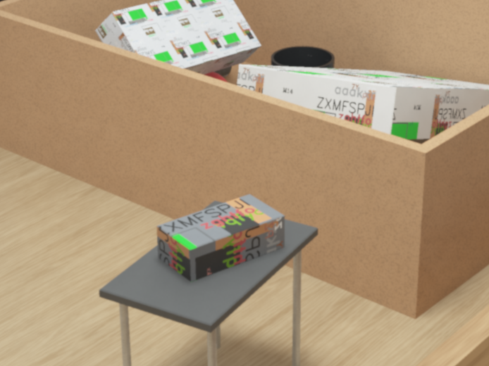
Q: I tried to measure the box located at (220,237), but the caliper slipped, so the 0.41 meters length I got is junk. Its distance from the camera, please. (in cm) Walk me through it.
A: Actual size ≈ 10.4 cm
Edges: (159, 258), (284, 216)
Apparent size = √((284 - 159)² + (258 - 216)²) = 132 px
Focal length ≈ 1310 px
Distance = focal length × actual size / apparent size = 1310 × 10.4 / 132 = 103.2 cm
